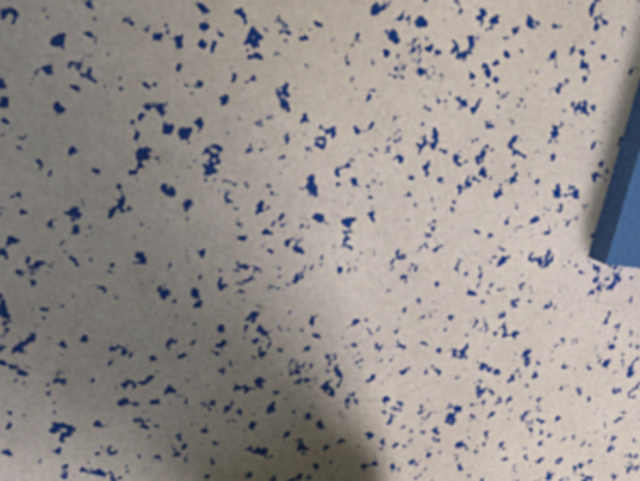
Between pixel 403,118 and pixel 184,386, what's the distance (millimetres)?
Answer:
43 mm.
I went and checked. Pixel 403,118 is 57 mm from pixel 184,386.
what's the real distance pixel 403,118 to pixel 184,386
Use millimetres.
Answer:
57 mm.
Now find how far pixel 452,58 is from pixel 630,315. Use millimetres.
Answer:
70 mm.
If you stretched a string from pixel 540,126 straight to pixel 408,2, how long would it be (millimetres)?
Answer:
34 mm.
